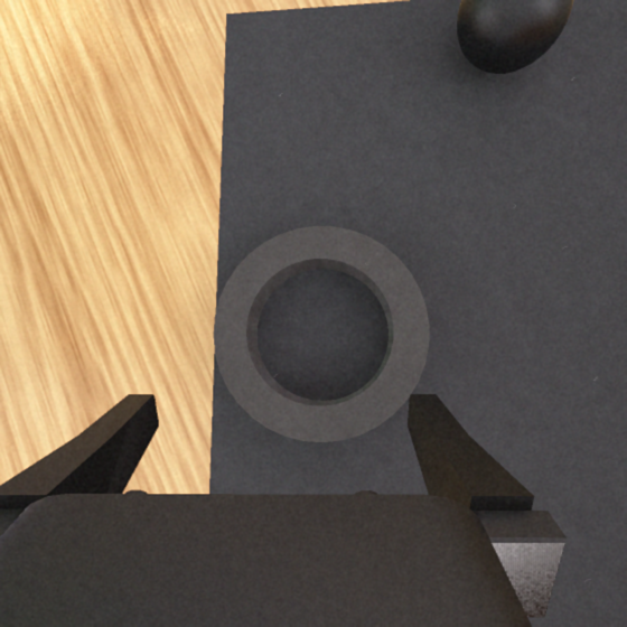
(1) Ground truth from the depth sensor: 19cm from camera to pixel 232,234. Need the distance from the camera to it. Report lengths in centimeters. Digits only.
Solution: 19
